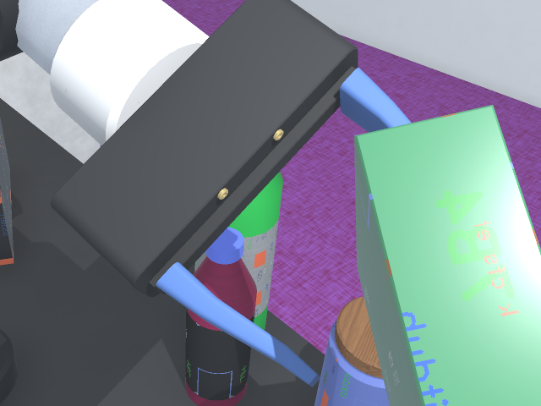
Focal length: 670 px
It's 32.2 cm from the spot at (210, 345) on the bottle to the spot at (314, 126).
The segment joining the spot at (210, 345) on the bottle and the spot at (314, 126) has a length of 32.2 cm.
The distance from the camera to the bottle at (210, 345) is 56.6 cm.
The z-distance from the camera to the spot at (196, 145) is 27.9 cm.
